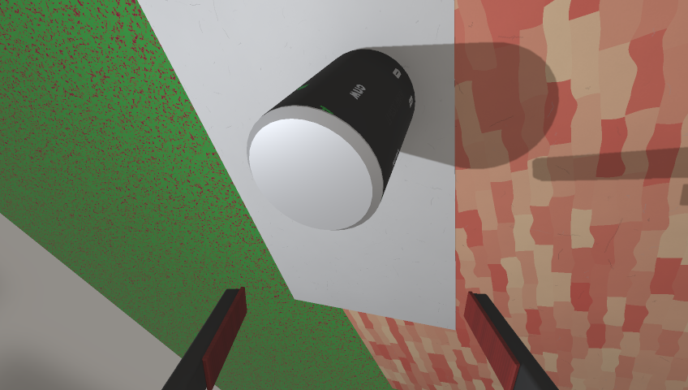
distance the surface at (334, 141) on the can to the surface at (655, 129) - 200 mm.
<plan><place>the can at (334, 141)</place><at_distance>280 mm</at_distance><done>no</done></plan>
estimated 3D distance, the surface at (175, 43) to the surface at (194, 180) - 1492 mm.
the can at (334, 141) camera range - 126 mm.
